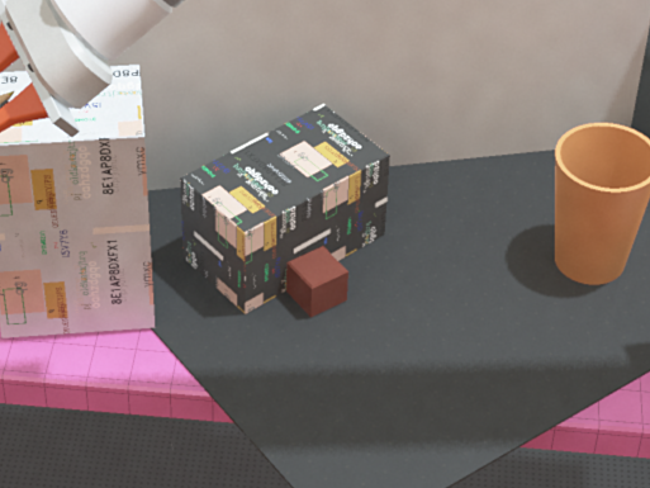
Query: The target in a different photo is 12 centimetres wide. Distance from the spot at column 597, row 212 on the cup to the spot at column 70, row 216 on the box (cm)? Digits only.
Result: 33.8
